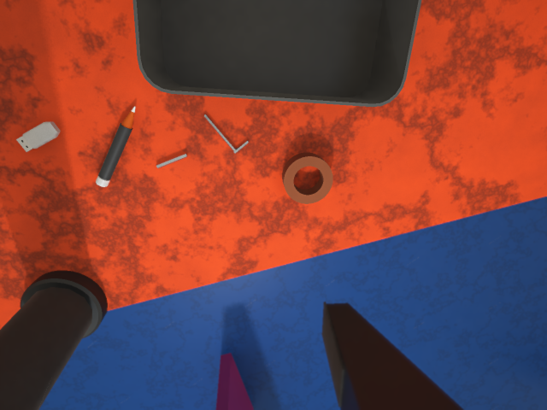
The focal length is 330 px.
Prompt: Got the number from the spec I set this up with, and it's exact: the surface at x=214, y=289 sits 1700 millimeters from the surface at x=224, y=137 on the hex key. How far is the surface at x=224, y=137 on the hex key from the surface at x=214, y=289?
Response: Using the given value, 1700 millimeters.

